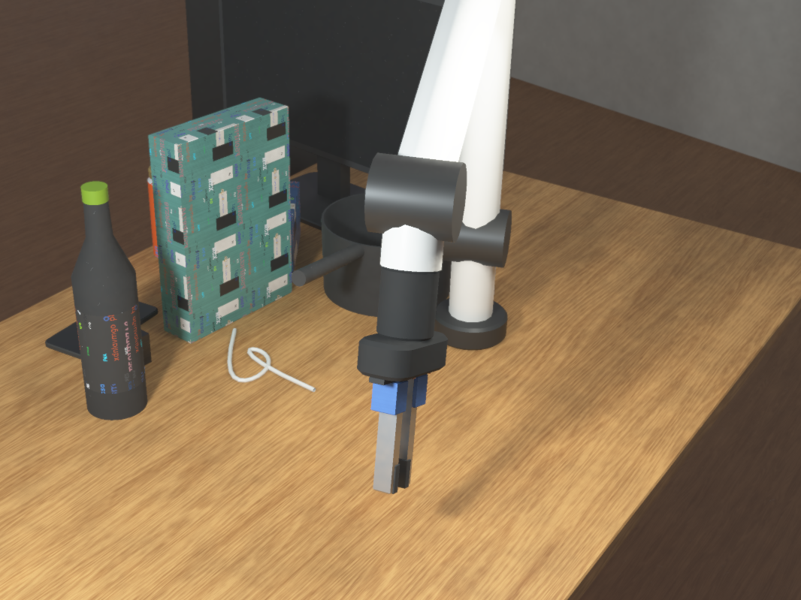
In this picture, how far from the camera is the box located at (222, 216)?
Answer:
162 cm
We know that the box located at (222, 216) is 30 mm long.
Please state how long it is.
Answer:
About 30 cm, going by the photo. Is 30 mm a typo?
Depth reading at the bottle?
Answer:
142 cm
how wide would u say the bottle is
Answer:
7 cm
